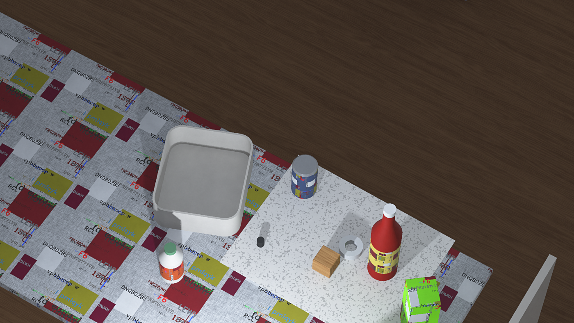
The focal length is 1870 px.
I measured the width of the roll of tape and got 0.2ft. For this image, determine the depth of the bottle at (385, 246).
The depth is 15.1ft.
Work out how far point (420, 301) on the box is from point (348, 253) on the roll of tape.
Straight line: 1.1ft.
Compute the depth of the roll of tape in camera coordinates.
Depth: 15.7ft.
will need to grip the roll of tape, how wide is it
It's 0.2ft, as stated.
